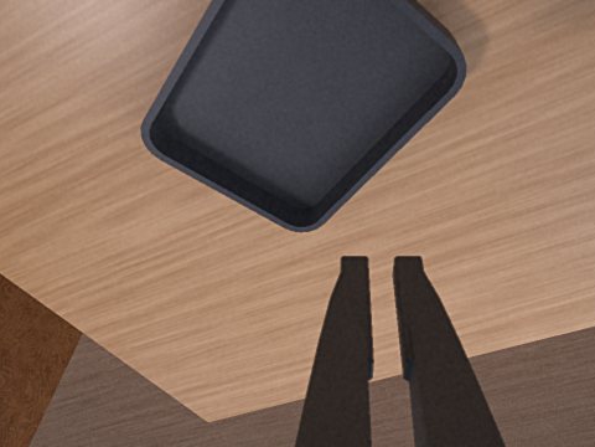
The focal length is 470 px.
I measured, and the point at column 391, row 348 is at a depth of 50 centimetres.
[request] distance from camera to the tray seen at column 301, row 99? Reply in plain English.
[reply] The tray seen at column 301, row 99 is at a depth of 31.2 centimetres.
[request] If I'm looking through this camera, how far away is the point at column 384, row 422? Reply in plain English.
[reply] The depth of the point at column 384, row 422 is 276.6 centimetres.
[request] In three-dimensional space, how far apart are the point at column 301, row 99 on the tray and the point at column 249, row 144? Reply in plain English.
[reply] A straight line from the point at column 301, row 99 on the tray to the point at column 249, row 144 would be 5.1 centimetres long.
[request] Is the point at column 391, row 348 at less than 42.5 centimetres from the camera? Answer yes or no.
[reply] no
